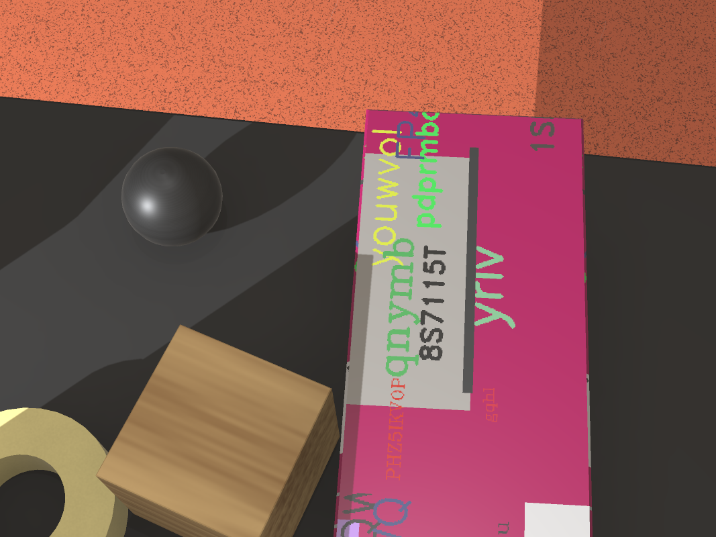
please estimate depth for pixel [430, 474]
Roughly 28.7 cm.

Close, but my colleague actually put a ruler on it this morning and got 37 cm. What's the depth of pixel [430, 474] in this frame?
37 cm.

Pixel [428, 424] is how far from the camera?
It's 37.7 cm away.

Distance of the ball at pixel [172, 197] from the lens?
The camera is 48.1 cm from the ball at pixel [172, 197].

